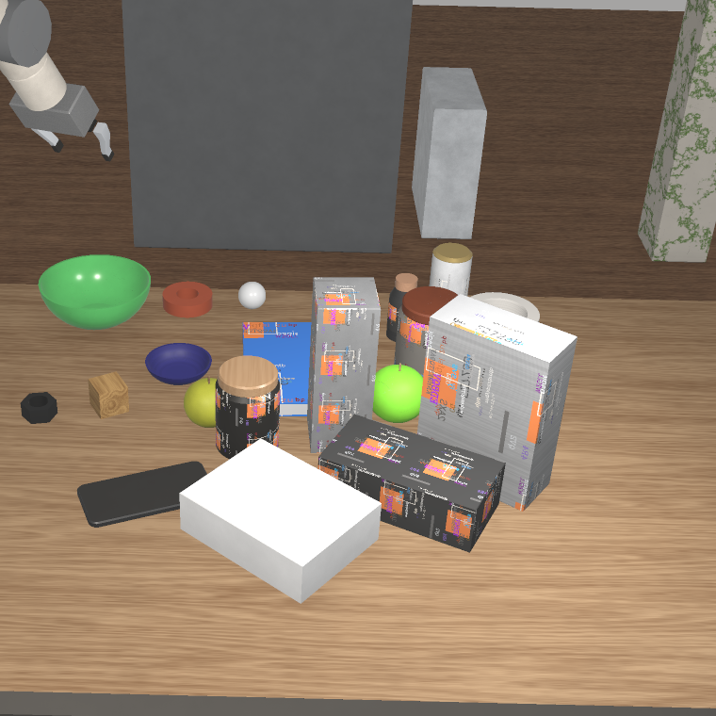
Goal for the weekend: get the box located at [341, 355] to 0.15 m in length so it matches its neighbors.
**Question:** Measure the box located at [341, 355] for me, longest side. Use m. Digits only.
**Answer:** 0.18

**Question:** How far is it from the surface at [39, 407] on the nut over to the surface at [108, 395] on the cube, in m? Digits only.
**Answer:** 0.09

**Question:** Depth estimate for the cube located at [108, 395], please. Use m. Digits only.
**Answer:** 1.48

